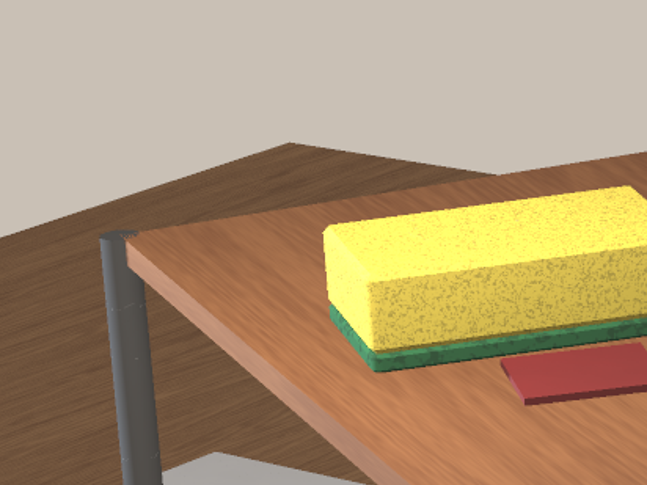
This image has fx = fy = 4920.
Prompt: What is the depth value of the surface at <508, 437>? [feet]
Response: 4.9

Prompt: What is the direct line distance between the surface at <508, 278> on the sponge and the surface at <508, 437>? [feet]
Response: 0.3

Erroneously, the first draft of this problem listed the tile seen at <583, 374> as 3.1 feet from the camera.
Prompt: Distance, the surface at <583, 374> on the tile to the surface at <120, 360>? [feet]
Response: 0.9

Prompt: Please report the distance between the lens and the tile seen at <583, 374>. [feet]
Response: 5

